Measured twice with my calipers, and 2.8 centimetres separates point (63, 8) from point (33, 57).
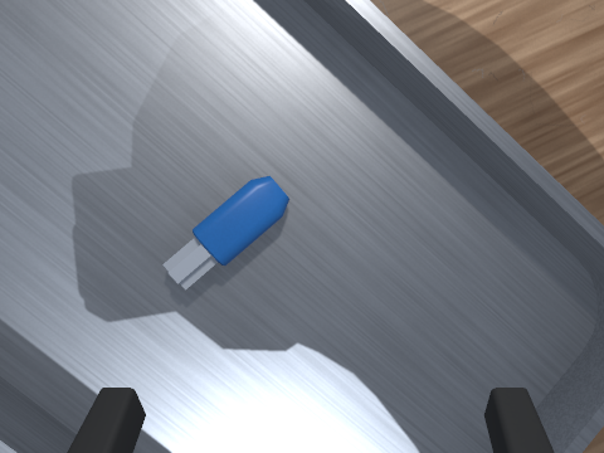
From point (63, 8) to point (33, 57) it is 2.8 centimetres.
